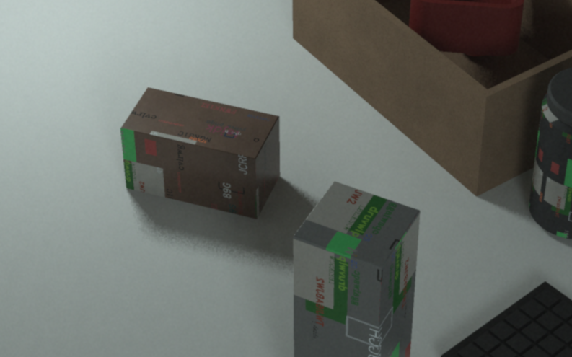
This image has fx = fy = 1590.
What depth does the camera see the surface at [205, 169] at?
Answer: ~1441 mm
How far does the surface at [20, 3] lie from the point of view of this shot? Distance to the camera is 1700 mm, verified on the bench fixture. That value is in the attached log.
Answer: 1700 mm
